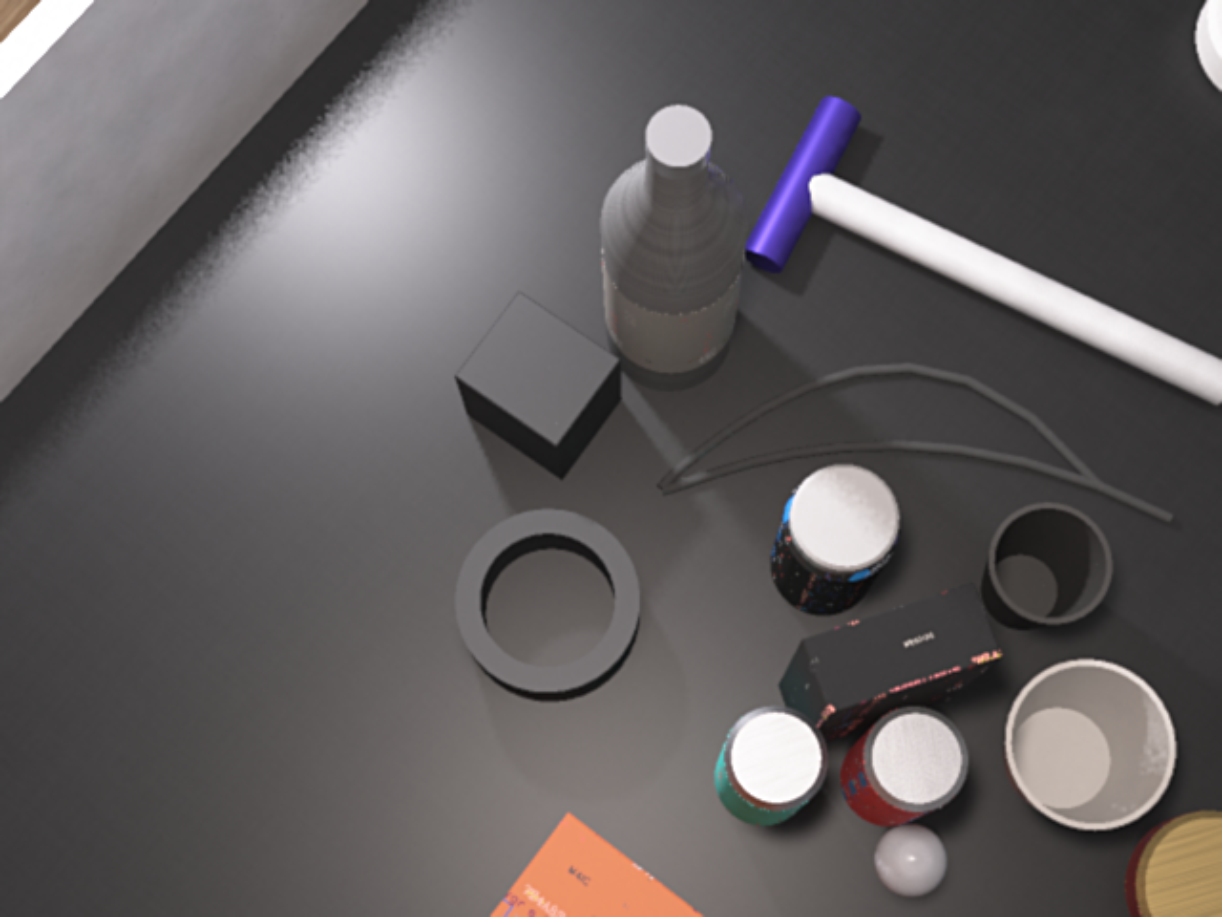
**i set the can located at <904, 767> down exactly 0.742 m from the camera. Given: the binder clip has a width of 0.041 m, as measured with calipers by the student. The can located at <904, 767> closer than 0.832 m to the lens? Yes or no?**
yes

